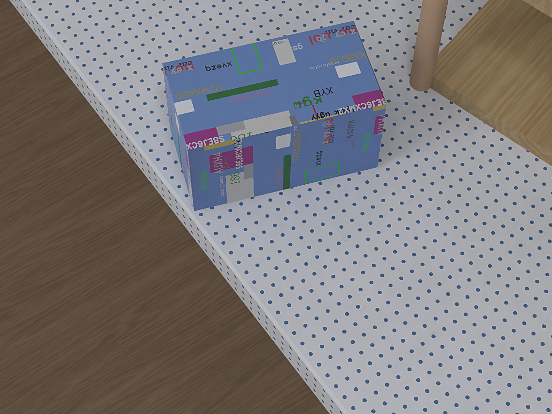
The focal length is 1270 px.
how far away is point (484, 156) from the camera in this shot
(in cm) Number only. 84.6
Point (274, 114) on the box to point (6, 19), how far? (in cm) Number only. 139.3
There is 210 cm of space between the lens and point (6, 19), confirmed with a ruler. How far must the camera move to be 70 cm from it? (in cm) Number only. 140
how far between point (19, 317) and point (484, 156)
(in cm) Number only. 111.5
